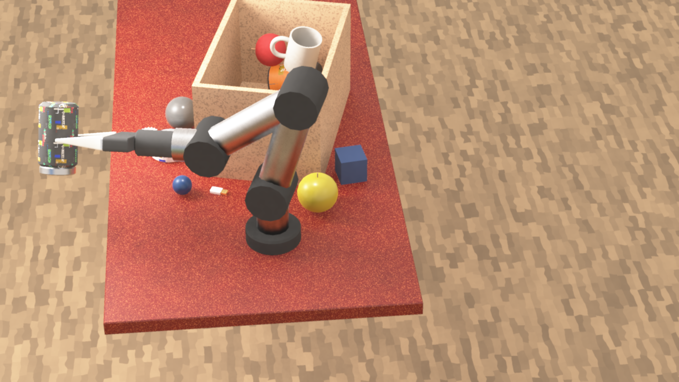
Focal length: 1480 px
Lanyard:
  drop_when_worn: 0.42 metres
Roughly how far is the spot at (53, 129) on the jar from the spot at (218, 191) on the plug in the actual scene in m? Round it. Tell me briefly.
Close to 0.4 metres.
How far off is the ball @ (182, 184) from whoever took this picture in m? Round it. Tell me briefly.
Approximately 3 metres.
